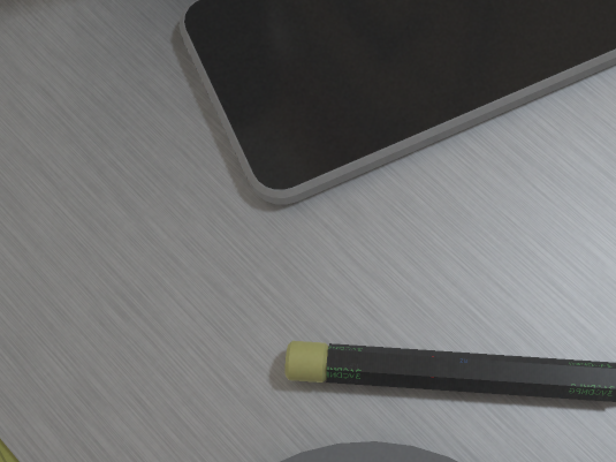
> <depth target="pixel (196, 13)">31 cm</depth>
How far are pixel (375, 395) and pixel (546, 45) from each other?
15 cm
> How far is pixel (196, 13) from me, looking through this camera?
31 cm
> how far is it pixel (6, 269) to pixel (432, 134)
16 cm
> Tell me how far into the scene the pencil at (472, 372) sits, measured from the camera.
25 cm
